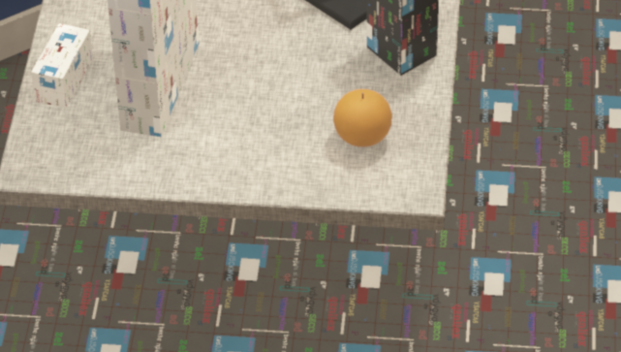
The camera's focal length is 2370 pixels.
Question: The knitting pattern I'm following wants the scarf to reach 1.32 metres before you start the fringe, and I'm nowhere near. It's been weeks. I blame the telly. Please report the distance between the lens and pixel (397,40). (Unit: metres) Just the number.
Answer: 3.21

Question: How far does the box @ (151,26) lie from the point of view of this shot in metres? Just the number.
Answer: 3.03

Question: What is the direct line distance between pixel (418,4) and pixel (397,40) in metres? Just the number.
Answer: 0.06

